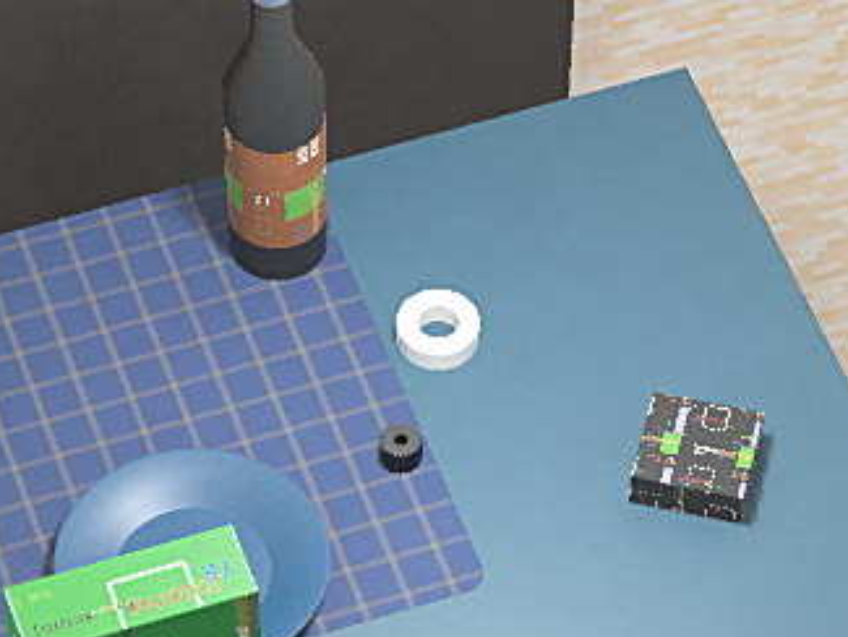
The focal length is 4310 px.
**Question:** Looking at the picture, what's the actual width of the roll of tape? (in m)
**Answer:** In reality, the roll of tape is 0.06 meters wide.

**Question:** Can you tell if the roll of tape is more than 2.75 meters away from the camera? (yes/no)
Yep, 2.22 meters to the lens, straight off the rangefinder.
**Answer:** no

